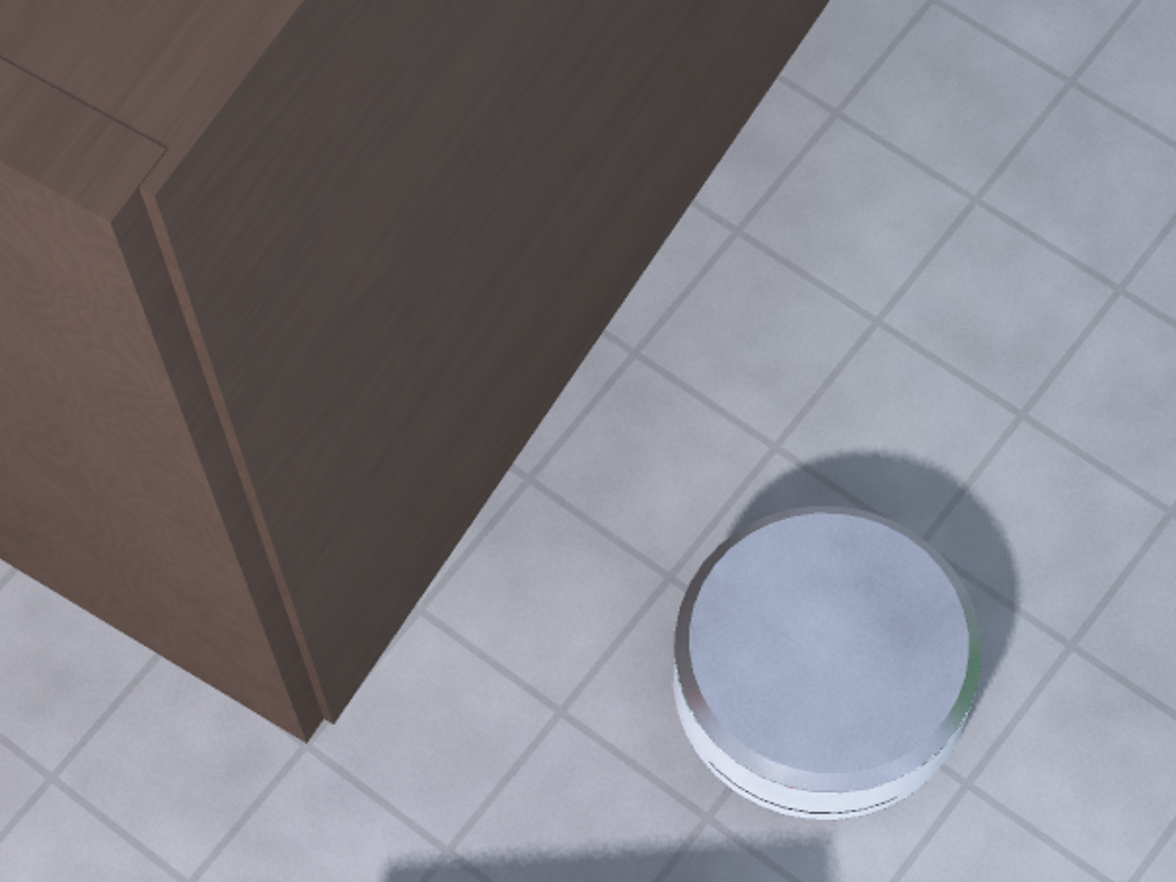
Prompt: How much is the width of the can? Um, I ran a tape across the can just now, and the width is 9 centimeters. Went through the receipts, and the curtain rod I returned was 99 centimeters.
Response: 9 centimeters.

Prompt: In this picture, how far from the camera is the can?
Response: 77 centimeters.

